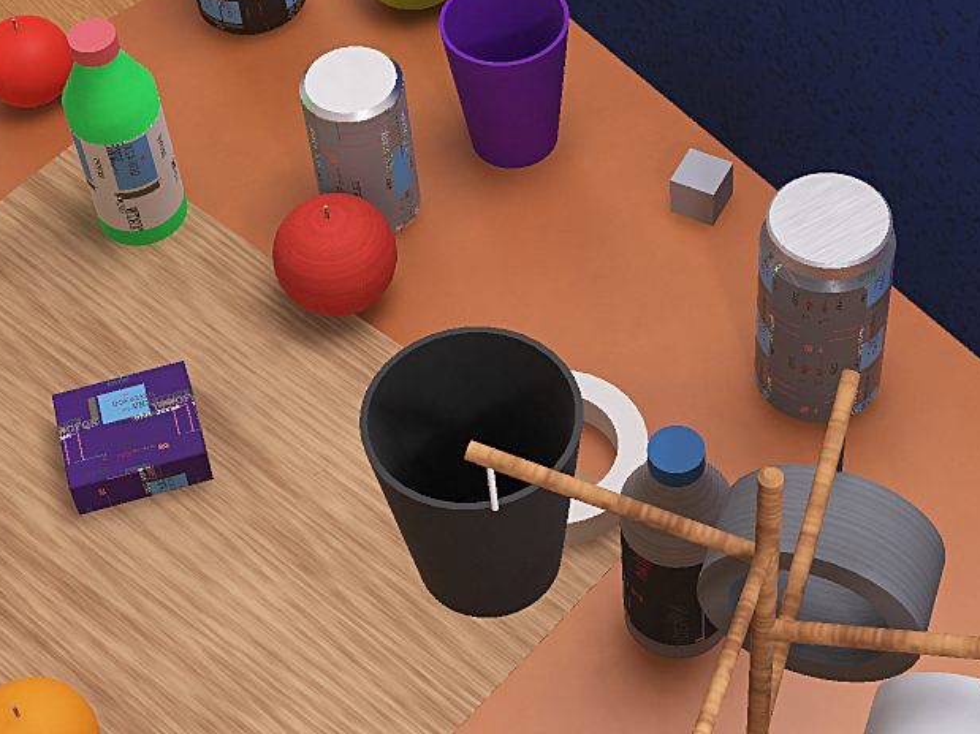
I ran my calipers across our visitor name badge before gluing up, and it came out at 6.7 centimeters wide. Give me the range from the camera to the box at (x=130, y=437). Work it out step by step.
Real size ≈ 8.3 cm
Endpoints: (64, 455), (198, 420)
Size in the image = √((198 − 64)² + (455 − 420)²) = 138 px
Focal length ≈ 2180 px
Depth = focal length × real size / size in the image = 2180 × 8.3 / 138 = 131.1 cm
